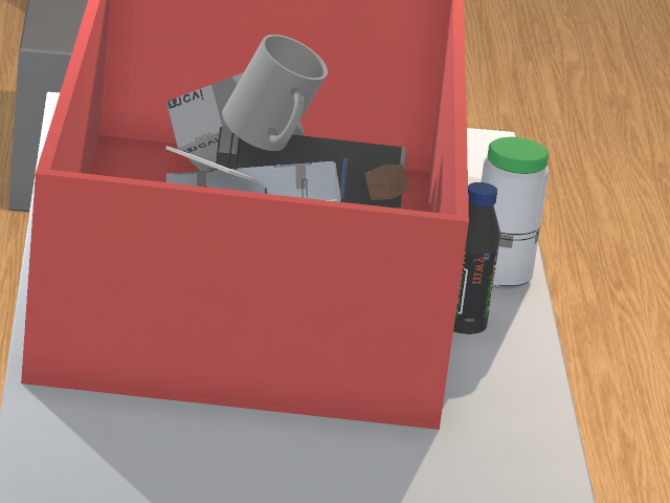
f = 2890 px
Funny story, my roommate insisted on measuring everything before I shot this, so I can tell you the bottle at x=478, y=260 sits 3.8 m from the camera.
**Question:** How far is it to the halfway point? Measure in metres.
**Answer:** 1.9 m

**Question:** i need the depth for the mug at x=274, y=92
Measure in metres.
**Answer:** 3.93 m

